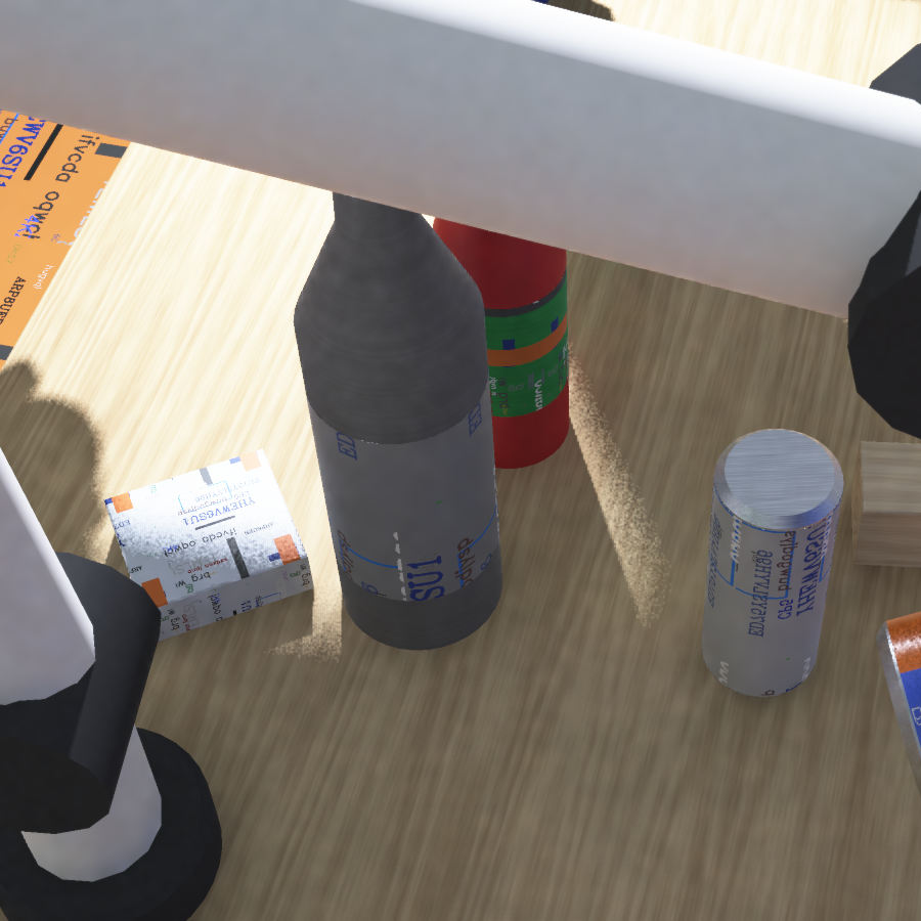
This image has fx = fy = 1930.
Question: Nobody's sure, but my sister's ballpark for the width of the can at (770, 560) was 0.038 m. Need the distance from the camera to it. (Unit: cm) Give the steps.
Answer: True size ≈ 5.1 cm
Edges: (708, 558), (830, 567)
Size in pixels = sqrt((830 - 708)^2 + (567 - 558)^2) = 122 px
Depth = focal length * true size / size in pixels = 1930 * 5.1 / 122 = 80.7 cm
